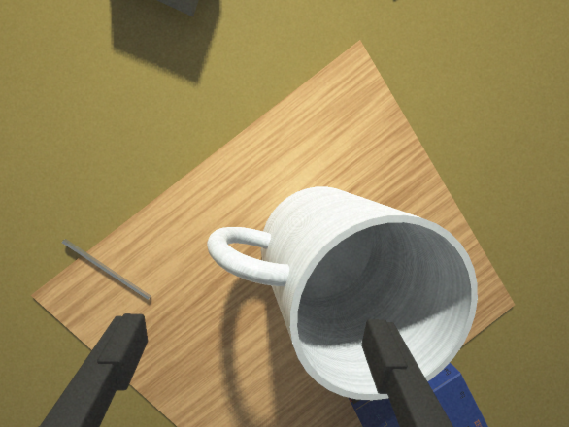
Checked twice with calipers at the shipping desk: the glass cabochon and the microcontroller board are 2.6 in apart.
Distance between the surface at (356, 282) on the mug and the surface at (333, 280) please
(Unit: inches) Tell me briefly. From the surface at (356, 282) on the mug to the surface at (333, 280) it is 0.7 in.
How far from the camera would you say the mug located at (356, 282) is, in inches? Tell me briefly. Relative to the camera, the mug located at (356, 282) sits at a depth of 9.4 in.
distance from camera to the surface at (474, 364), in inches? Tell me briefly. The camera sees the surface at (474, 364) at a depth of 11.3 in.
